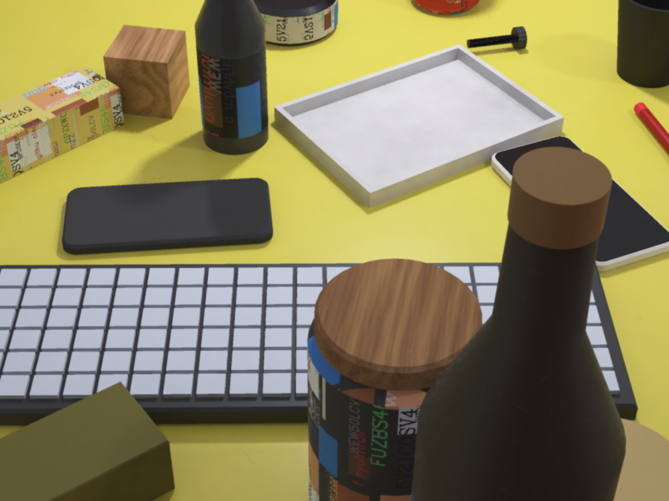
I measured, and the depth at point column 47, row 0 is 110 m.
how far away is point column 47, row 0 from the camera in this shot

It looks closer to 106.9 cm, so I'd double-check that 110 m.

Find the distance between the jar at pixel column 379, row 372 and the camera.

It's about 51.2 cm away.

